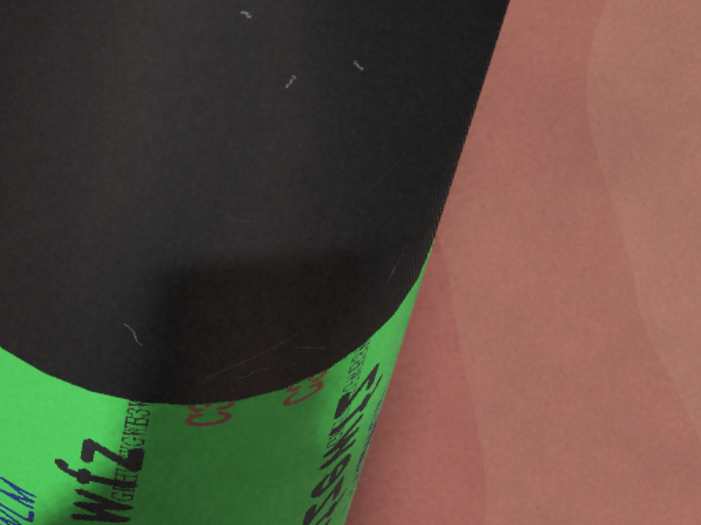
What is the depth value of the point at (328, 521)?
63 cm
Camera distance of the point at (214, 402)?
55.4 cm
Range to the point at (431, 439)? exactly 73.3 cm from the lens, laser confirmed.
73.3 cm
